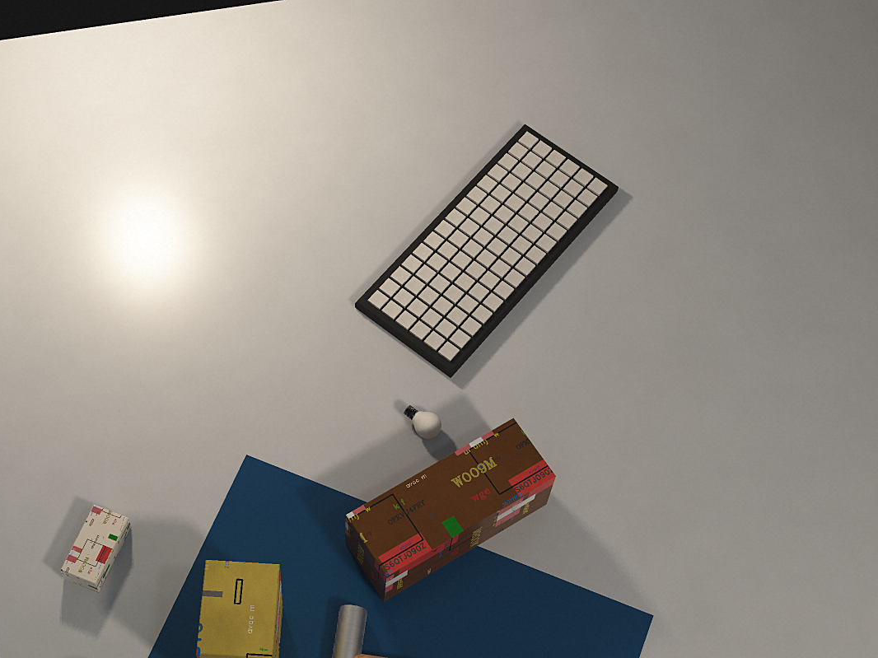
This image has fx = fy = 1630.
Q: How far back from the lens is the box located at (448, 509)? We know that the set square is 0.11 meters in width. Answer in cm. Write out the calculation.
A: Physical span: about 9.3 cm
Opposite edges: (426, 468), (473, 547)
Span in pixels = sqrt((473 - 426)^2 + (547 - 468)^2) = 92 px
Distance from the camera = focal length * physical span / span in pixels = 1630 * 9.3 / 92 = 164.8 cm
